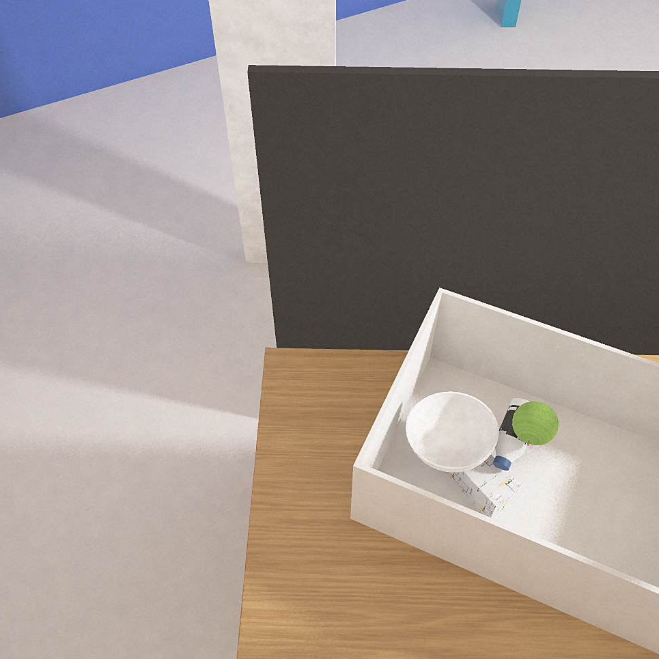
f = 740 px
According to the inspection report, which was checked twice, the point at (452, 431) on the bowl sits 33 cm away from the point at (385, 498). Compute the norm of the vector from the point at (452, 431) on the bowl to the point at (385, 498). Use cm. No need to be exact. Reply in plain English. As the crow flies, the point at (452, 431) on the bowl to the point at (385, 498) is 33 cm.
